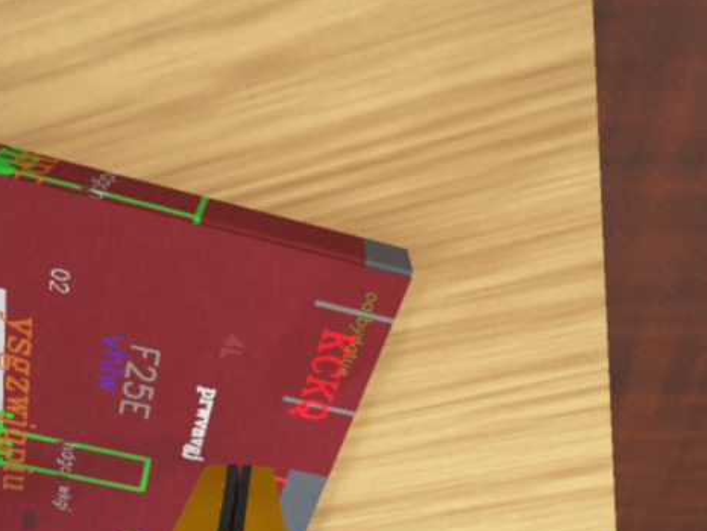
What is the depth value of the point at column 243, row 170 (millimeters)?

The depth is 112 mm.

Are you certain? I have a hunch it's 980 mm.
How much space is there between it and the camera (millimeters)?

The camera is 112 mm from the point at column 243, row 170.

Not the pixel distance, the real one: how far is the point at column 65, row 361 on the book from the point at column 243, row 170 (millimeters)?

They're about 52 mm apart.

